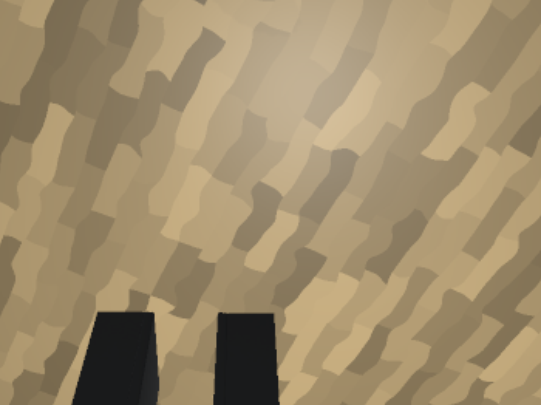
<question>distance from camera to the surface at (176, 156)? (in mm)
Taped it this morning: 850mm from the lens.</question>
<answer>850mm</answer>
